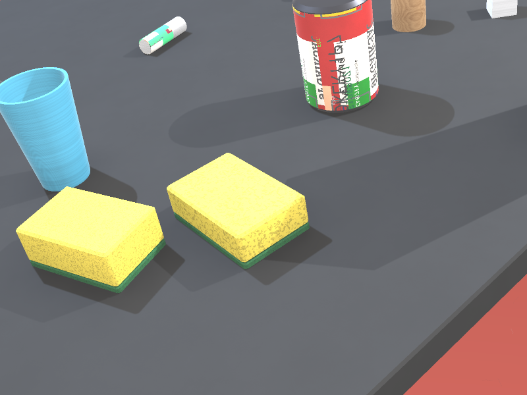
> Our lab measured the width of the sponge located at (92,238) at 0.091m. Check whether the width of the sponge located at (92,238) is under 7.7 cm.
Nope.
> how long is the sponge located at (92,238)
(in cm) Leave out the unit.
13.5
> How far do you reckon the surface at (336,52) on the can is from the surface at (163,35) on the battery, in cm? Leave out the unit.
40.2
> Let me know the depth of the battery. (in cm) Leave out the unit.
116.6
